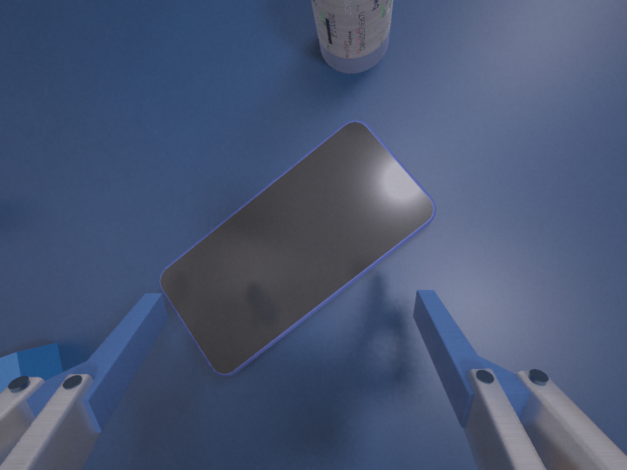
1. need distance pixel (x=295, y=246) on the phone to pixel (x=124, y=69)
18.1 cm
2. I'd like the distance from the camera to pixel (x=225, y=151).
21.5 cm
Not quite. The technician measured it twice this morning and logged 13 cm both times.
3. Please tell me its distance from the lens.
13 cm
